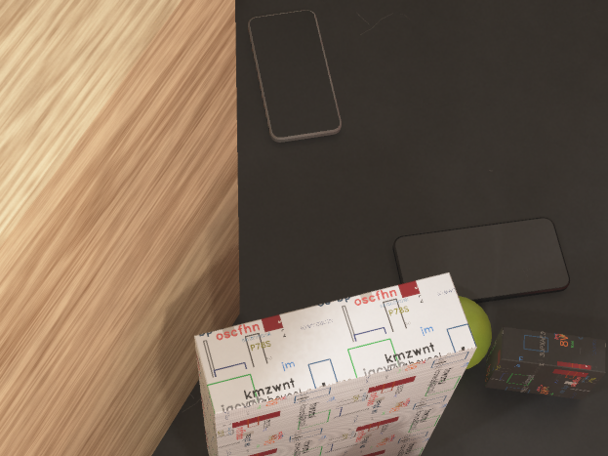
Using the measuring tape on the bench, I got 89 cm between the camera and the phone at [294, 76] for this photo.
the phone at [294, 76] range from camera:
89 cm
